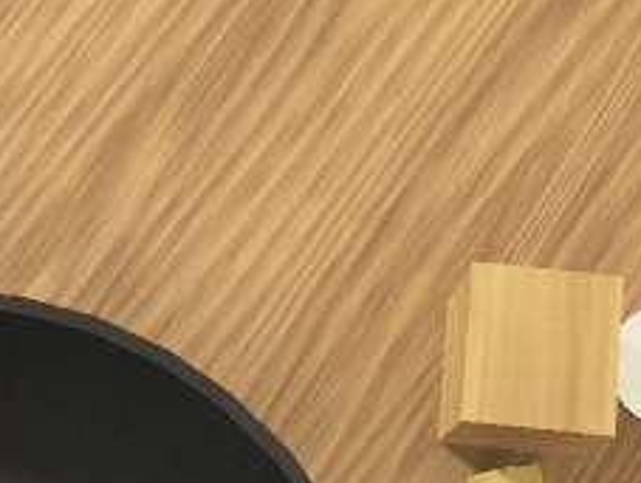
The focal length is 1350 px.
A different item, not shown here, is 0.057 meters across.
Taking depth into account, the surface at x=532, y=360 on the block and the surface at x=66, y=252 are 0.098 meters apart.
